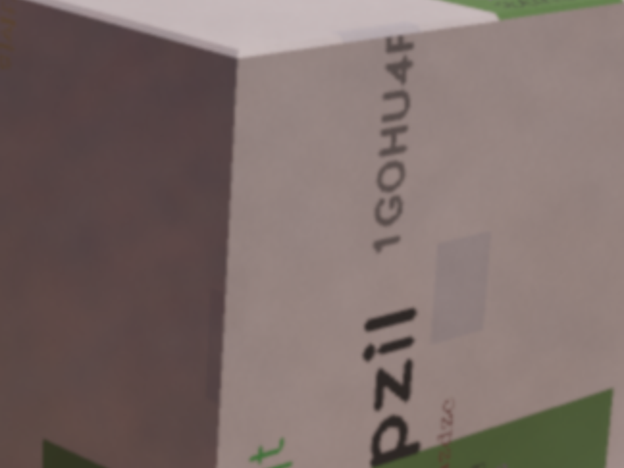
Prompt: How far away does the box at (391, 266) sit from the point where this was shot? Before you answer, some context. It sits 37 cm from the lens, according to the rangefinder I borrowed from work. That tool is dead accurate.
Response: The depth is 37 cm.

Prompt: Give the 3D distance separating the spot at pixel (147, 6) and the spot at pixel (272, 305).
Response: It comes to 5 cm.

